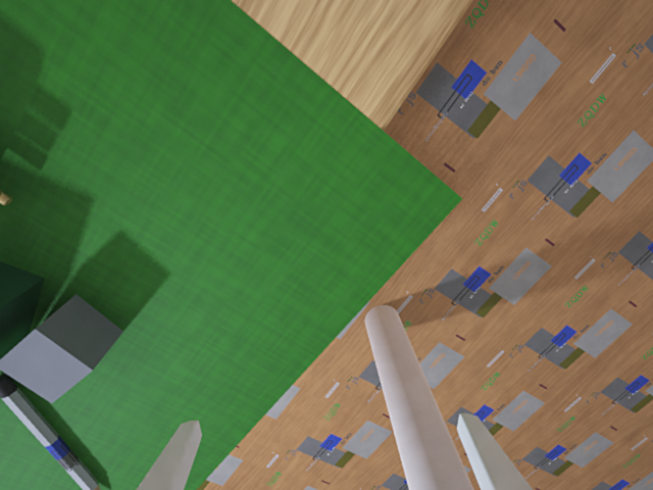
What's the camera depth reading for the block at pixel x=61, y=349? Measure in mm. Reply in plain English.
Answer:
Close to 167 mm.
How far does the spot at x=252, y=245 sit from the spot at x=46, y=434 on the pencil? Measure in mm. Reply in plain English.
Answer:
Just about 178 mm.
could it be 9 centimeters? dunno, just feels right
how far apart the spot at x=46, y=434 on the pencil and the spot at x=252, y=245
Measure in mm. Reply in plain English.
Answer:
Roughly 178 mm.
